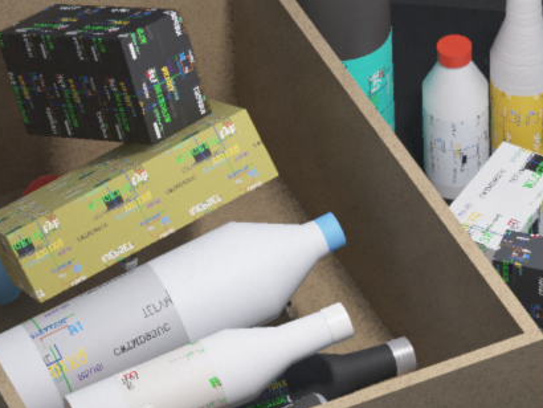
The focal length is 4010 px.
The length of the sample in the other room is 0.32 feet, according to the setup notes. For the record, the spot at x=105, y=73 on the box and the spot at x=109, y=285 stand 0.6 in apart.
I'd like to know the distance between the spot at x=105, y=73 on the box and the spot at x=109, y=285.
About 0.6 feet, going by the photo. Is 0.6 in a typo?
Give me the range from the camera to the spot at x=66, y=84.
That's 11 feet.
